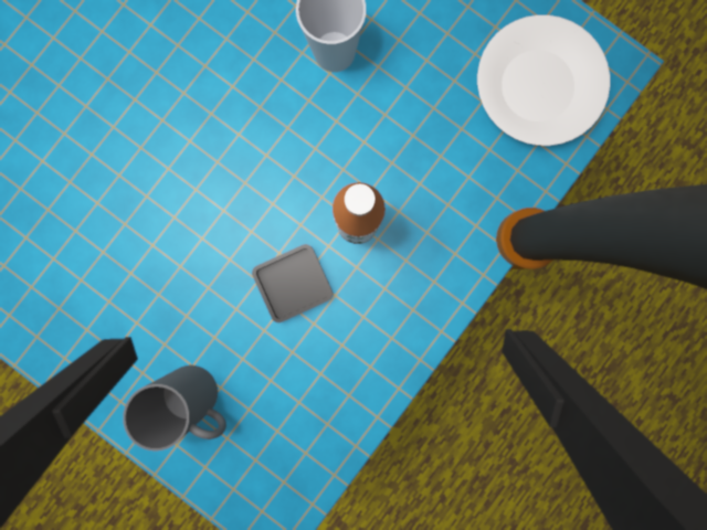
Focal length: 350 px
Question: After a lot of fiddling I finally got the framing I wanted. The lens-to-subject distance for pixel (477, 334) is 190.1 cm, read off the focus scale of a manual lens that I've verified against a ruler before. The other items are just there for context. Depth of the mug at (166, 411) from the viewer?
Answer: about 71.2 cm

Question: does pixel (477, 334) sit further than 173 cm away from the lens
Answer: yep

